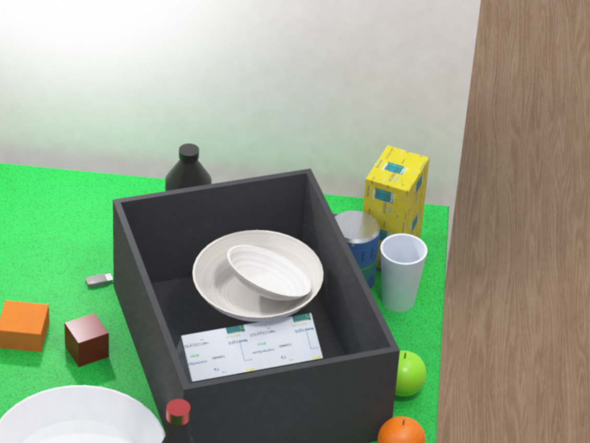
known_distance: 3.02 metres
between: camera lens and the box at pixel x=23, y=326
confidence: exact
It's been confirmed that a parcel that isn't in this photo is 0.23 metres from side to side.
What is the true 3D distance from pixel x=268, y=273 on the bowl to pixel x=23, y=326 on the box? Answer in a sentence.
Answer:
It comes to 0.36 metres.
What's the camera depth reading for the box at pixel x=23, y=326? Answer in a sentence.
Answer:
You said it's 3.02 metres.
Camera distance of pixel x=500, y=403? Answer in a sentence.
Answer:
It's 4.3 metres away.
